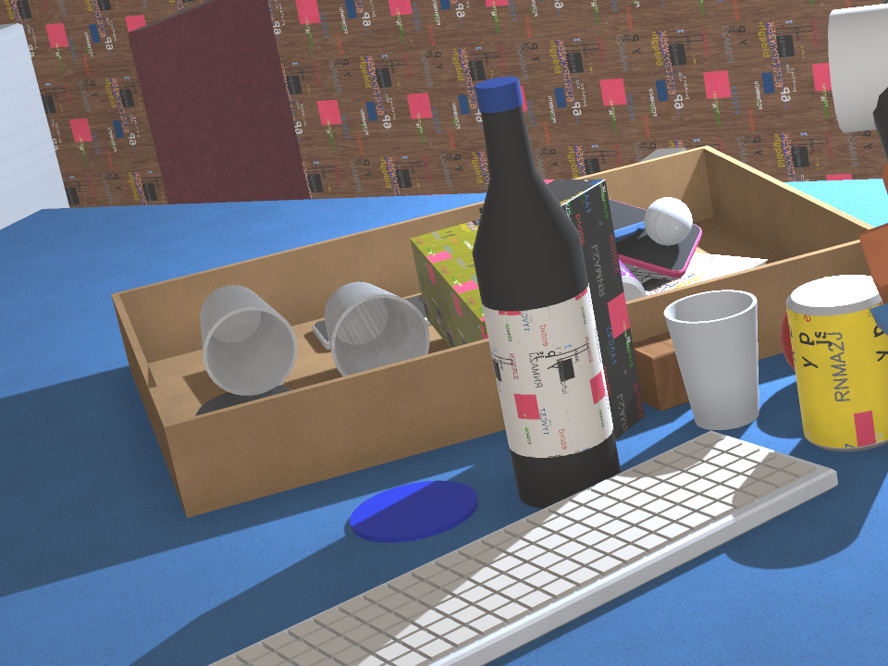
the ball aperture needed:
0.04m
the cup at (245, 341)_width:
0.09m
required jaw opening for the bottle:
0.07m
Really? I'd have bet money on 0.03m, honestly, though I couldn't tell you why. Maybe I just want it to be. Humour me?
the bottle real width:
0.07m
